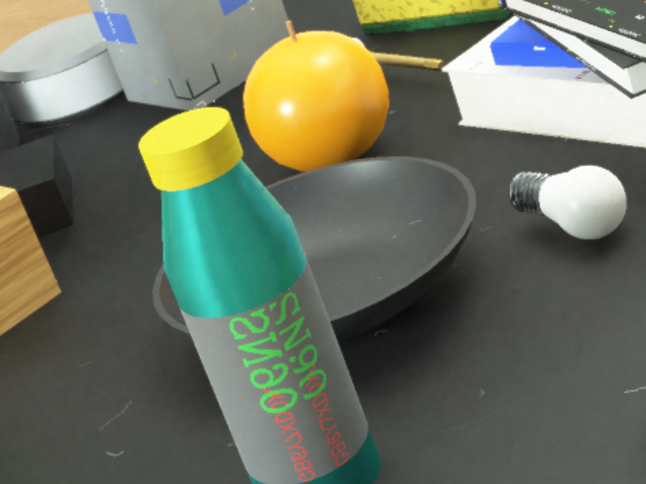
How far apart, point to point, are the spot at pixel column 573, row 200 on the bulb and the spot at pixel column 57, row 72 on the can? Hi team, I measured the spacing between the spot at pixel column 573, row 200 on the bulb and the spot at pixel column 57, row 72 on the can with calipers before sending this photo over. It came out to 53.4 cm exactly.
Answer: 53.4 cm.
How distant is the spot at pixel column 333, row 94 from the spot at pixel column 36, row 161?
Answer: 23.6 cm.
